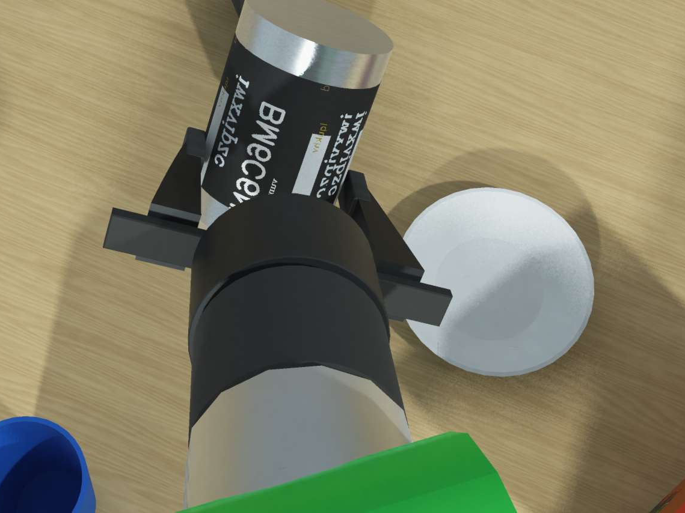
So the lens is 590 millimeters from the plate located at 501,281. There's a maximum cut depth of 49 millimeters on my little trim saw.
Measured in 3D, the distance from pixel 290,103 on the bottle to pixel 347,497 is 174 millimeters.
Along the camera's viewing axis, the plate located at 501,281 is 590 millimeters out.
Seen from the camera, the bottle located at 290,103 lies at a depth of 324 millimeters.
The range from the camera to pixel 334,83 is 322 millimeters.
